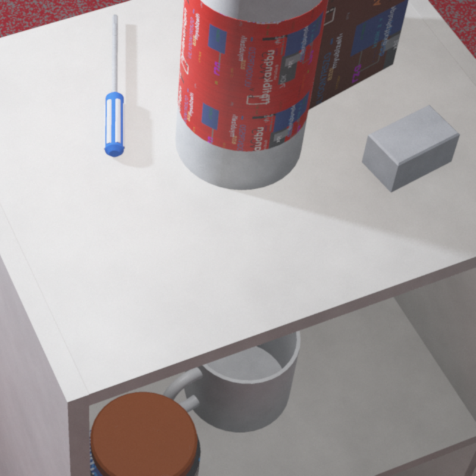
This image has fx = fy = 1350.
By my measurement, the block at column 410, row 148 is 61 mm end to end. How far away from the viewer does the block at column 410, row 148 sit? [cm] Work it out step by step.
True span = 6.1 cm, as given
Opposite edges: (368, 169), (451, 126)
Apparent span = sqrt((451 - 368)^2 + (169 - 126)^2) = 93 px
Depth = focal length * true span / apparent span = 1350 * 6.1 / 93 = 88.5 cm
